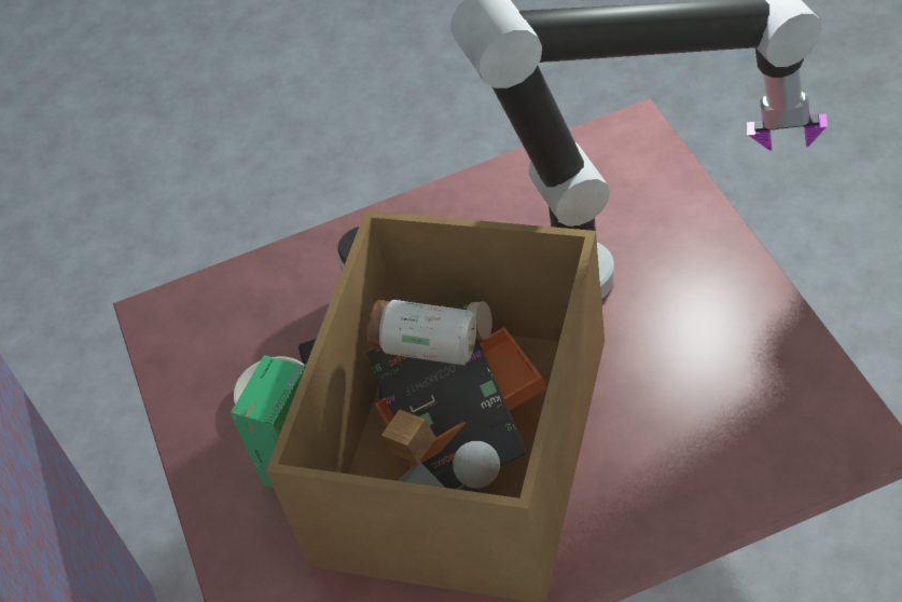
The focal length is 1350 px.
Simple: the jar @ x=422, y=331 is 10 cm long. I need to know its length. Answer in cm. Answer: 10 cm
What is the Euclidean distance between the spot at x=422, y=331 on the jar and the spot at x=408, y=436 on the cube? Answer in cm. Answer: 10 cm
